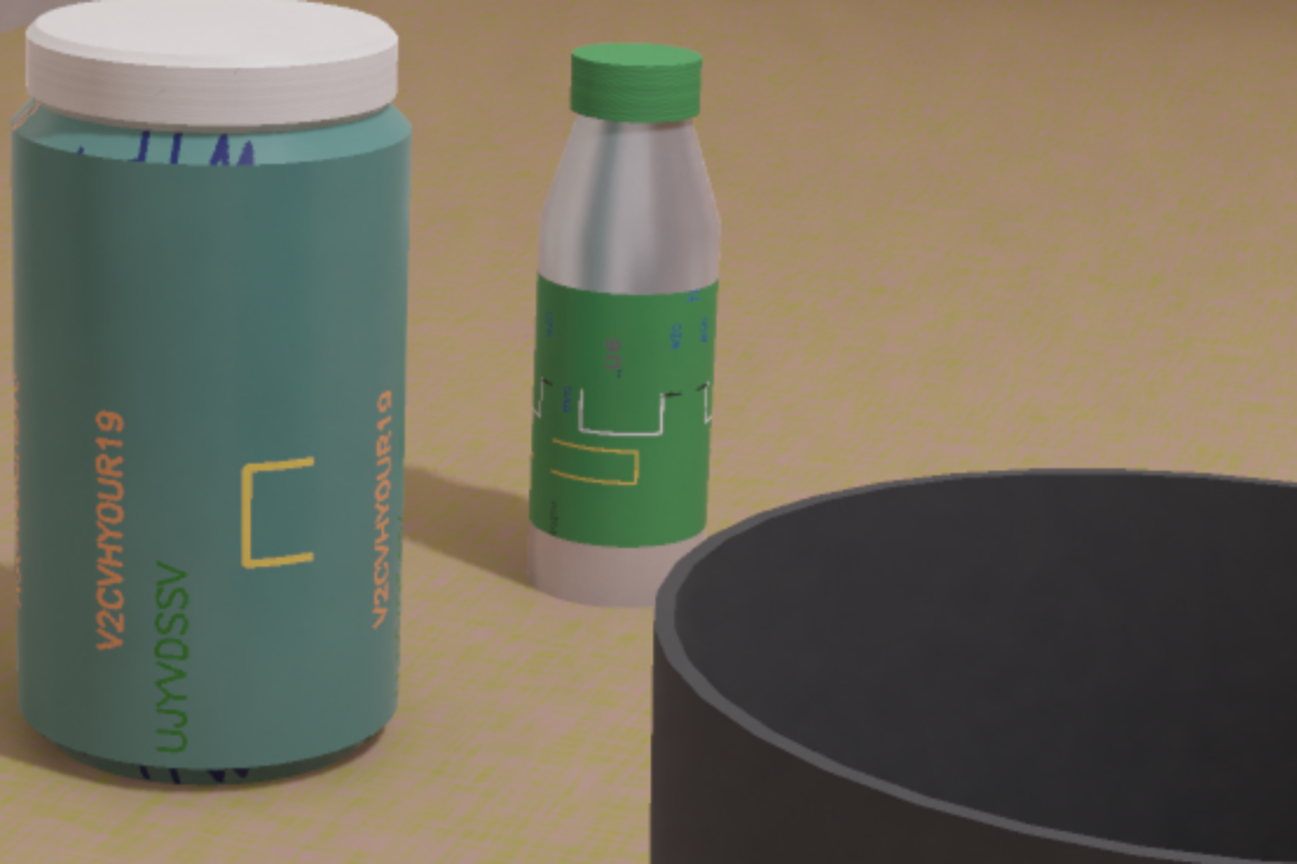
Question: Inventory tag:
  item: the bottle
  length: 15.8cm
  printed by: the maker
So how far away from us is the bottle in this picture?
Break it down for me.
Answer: True size ≈ 15.8 cm (given)
Endpoints: (613, 607), (637, 43)
Apparent size = √((637 - 613)² + (607 - 43)²) = 565 px
Focal length ≈ 3320 px
Depth = focal length × true size / apparent size = 3320 × 15.8 / 565 = 92.8 cm
